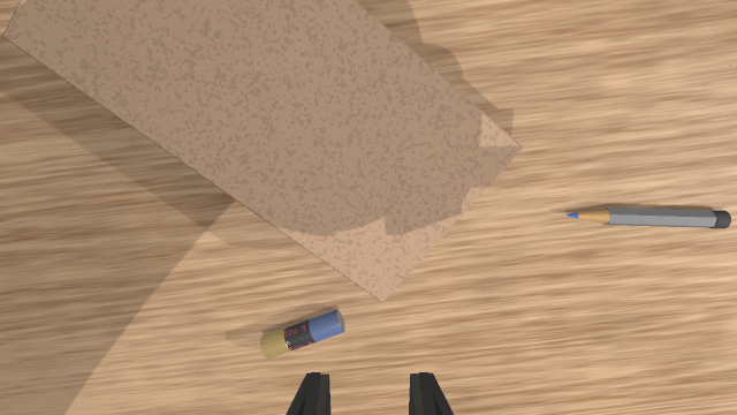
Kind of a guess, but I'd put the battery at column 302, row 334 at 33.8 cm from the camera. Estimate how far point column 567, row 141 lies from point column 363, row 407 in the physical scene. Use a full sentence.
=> Between point column 363, row 407 and point column 567, row 141, the distance is 21.1 cm.
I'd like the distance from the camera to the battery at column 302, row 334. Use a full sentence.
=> The distance from the camera to the battery at column 302, row 334 is 25.4 cm.
